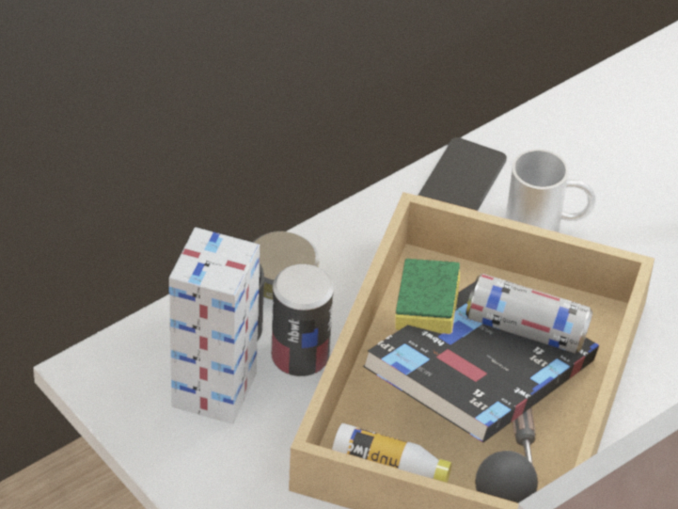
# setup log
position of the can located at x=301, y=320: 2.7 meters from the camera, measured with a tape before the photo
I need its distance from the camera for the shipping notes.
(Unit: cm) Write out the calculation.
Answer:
Depth ≈ 270.0 cm (given)
No estimate is needed, so the answer is 270.0 cm.
